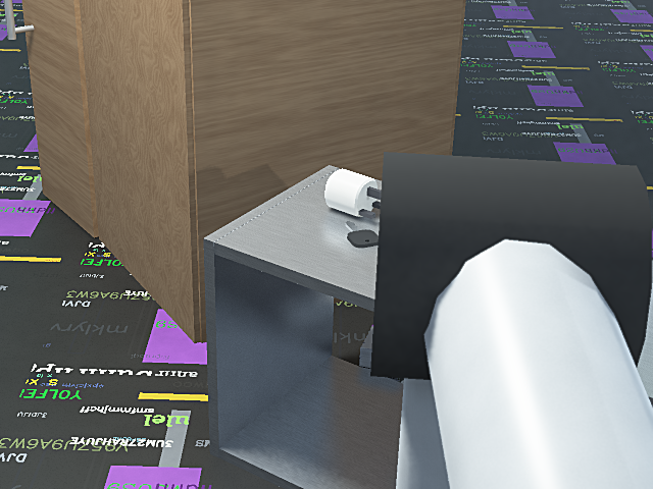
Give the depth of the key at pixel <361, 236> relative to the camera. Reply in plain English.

Along the camera's viewing axis, the key at pixel <361, 236> is 37 inches out.

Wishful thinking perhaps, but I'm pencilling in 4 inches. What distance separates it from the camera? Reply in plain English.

The range from the camera to the key at pixel <361, 236> is 37 inches.

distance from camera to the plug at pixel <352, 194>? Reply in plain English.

The camera sees the plug at pixel <352, 194> at a depth of 37.9 inches.

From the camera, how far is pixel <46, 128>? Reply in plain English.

The camera sees pixel <46, 128> at a depth of 58.2 inches.

